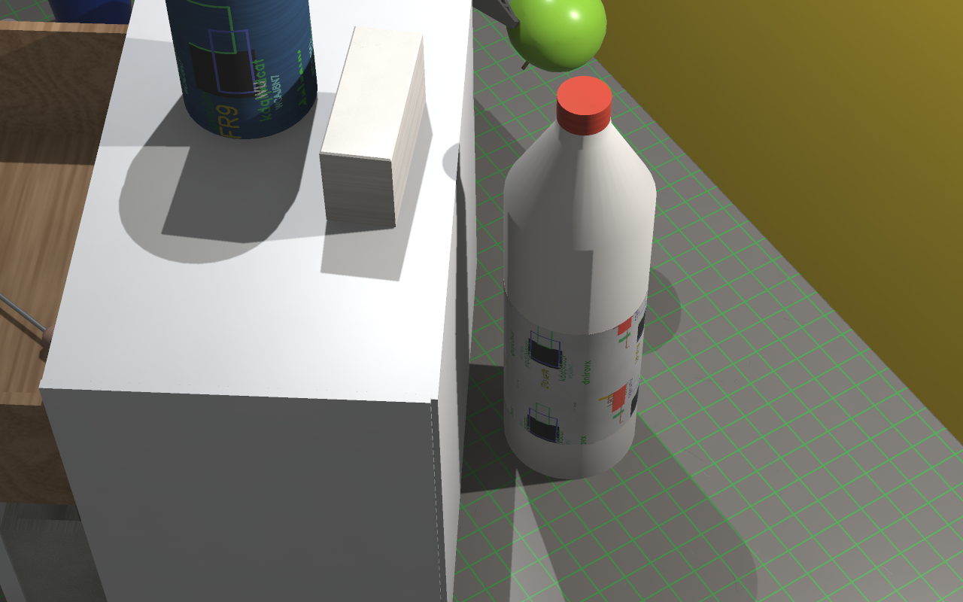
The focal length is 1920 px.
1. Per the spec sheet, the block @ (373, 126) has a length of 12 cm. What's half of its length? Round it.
Going by the figure you gave, it's 6 cm.
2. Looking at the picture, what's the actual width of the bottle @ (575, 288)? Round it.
9 cm
